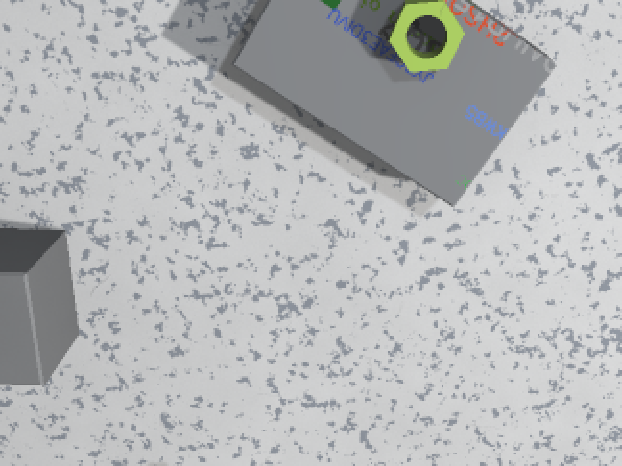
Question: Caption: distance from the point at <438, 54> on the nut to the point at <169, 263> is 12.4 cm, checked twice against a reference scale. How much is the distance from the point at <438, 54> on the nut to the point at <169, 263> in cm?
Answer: 12.4cm

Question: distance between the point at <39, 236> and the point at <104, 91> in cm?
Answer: 5.5cm

